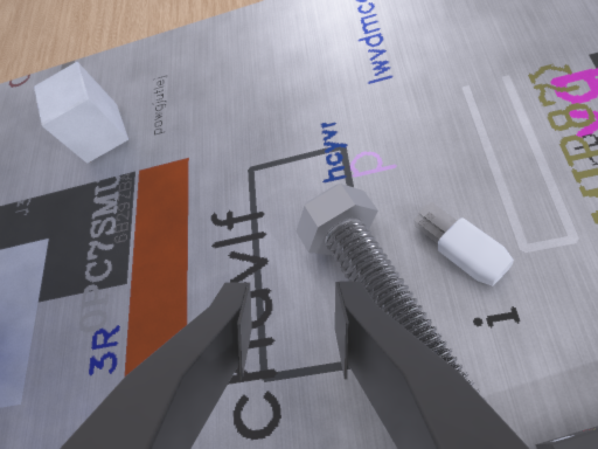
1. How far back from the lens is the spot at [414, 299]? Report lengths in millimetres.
Close to 178 millimetres.
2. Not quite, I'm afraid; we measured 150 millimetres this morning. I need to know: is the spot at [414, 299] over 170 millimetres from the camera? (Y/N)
N
